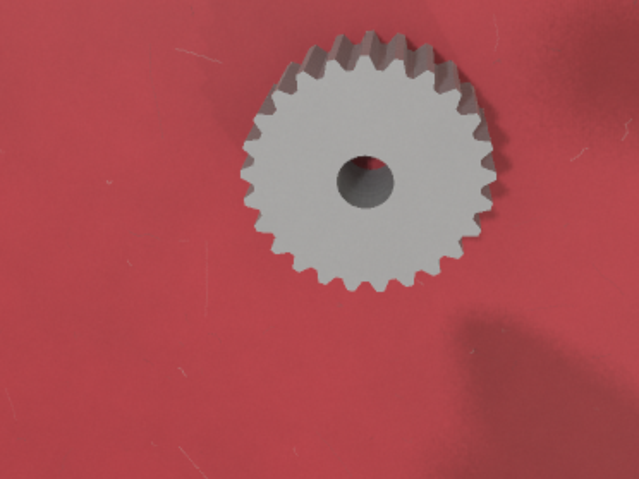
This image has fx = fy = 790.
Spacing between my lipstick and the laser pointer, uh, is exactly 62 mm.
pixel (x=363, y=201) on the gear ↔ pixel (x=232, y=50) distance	46 mm.
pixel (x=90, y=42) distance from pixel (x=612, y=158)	124 mm.
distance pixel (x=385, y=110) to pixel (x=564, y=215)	58 mm.
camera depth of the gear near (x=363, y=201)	174 mm.
